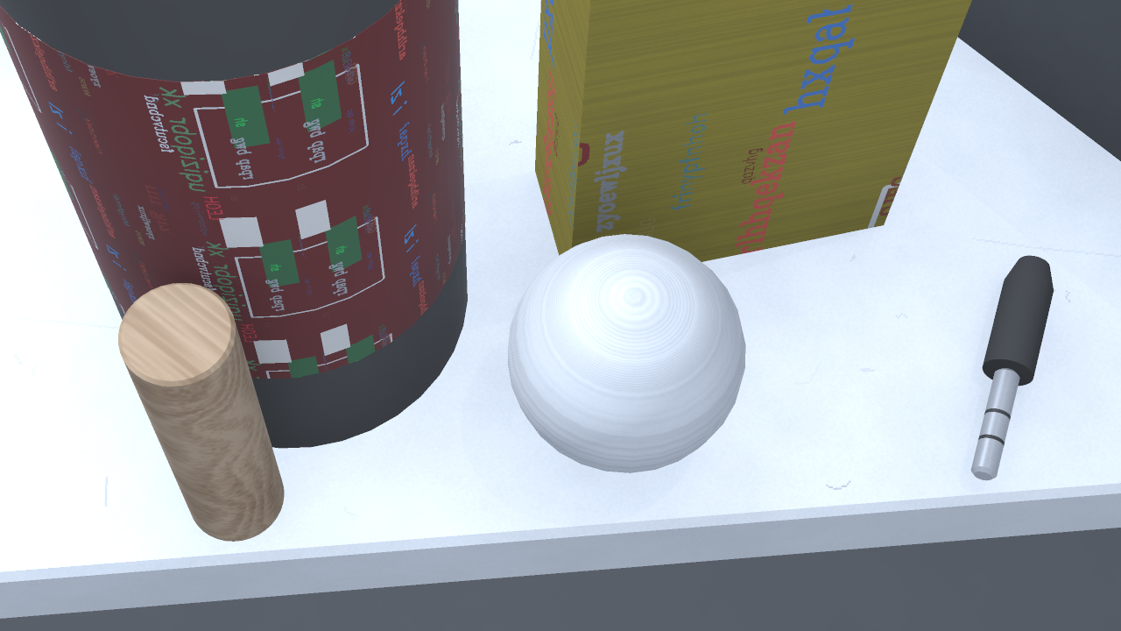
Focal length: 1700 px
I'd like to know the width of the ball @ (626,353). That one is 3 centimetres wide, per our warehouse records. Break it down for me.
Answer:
Physical size ≈ 3.0 cm (given)
So the width is 3.0 cm.
